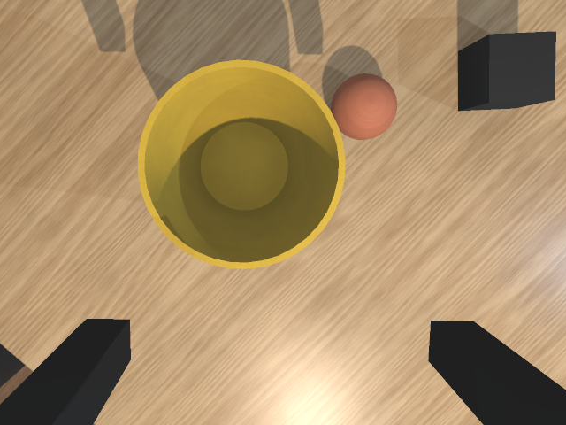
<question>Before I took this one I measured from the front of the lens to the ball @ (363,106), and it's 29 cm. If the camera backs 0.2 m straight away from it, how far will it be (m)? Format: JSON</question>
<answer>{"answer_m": 0.49}</answer>
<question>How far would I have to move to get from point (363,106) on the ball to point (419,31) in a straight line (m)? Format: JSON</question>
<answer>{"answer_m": 0.089}</answer>
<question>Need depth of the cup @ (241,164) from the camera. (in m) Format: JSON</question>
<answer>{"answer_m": 0.327}</answer>
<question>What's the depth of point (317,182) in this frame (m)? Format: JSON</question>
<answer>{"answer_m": 0.252}</answer>
